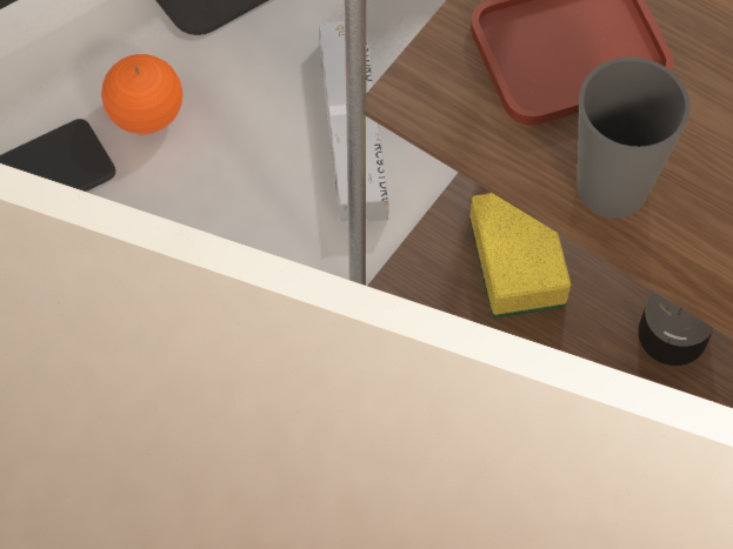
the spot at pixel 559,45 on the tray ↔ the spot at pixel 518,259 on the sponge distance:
26.9 cm
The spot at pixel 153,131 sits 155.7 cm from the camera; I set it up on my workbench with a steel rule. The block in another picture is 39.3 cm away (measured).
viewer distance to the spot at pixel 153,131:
155.7 cm
